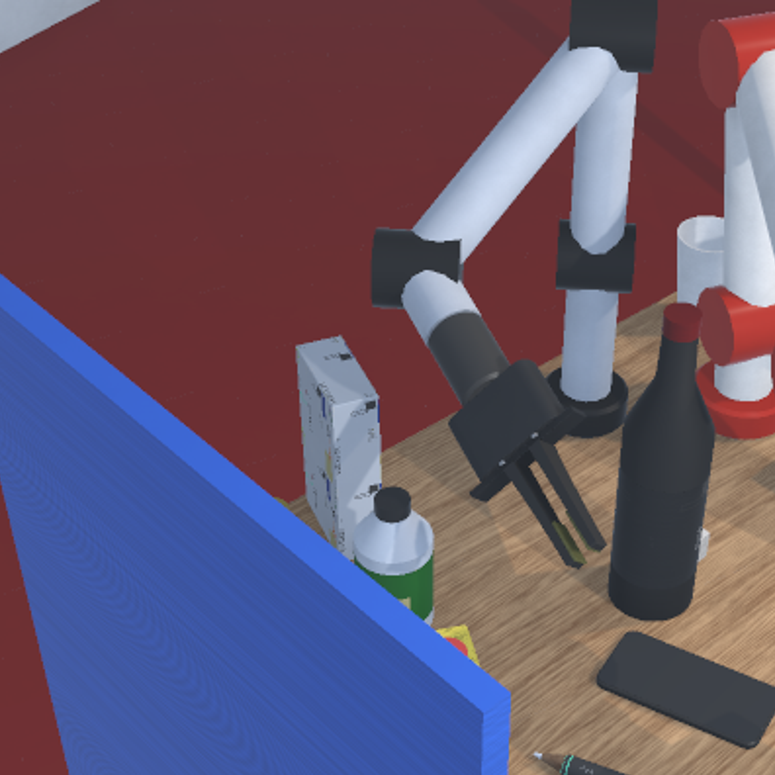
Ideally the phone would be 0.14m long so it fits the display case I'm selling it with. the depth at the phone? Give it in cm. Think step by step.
True size ≈ 14.5 cm
Opposite edges: (609, 656), (768, 721)
Size in the image = sqrt((768 - 609)^2 + (721 - 656)^2) = 172 px
Focal length ≈ 1630 px
Distance = focal length * true size / size in the image = 1630 * 14.5 / 172 = 137.4 cm
